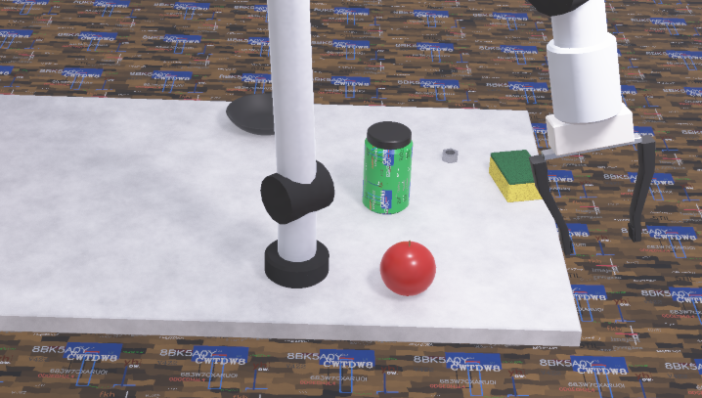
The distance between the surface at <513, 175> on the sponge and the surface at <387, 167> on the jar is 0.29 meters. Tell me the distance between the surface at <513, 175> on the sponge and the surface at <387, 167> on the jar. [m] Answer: 0.29 meters
